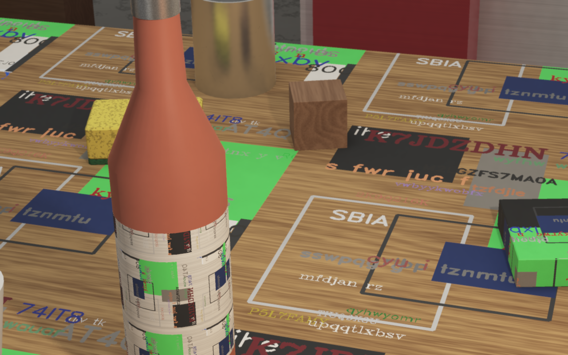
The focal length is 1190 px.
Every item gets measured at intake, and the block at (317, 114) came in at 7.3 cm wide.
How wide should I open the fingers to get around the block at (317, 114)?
For the block at (317, 114), the width is 7.3 cm.
